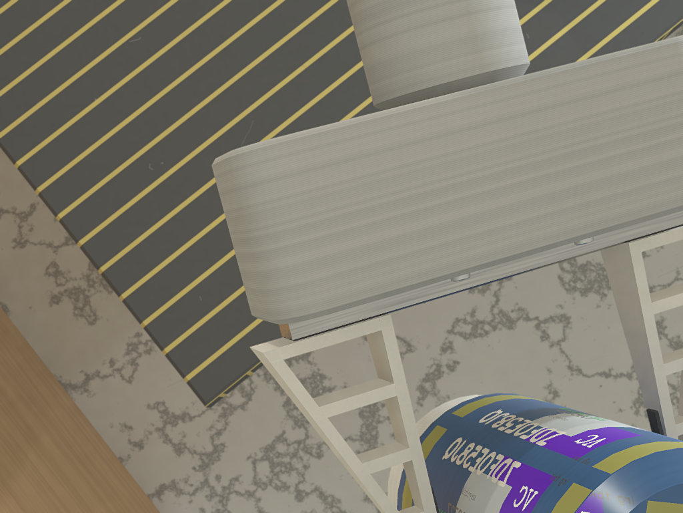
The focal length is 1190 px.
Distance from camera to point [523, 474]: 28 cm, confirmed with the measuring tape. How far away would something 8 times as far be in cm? 224 centimetres
